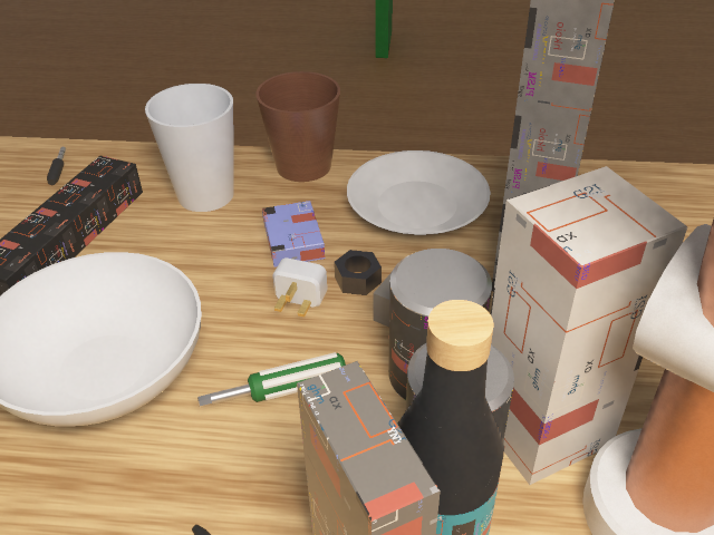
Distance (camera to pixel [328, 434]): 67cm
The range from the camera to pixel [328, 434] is 67cm.
